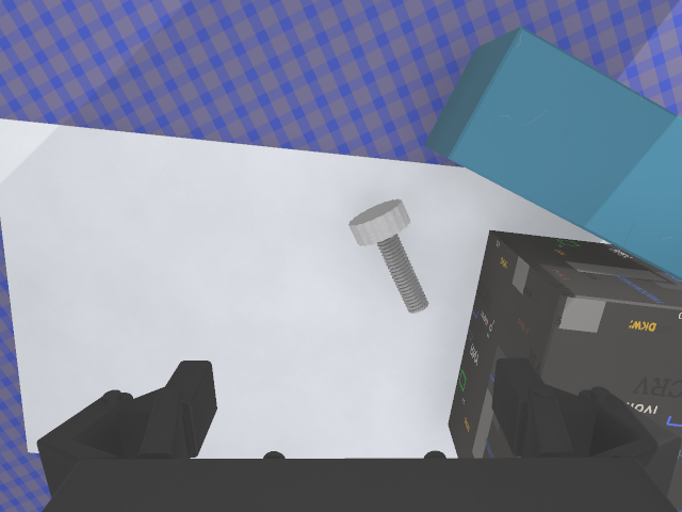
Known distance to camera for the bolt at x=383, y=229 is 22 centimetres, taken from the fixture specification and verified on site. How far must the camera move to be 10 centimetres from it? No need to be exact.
12 centimetres

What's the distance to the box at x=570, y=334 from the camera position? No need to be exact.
17 centimetres

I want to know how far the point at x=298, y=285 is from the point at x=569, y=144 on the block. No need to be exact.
15 centimetres

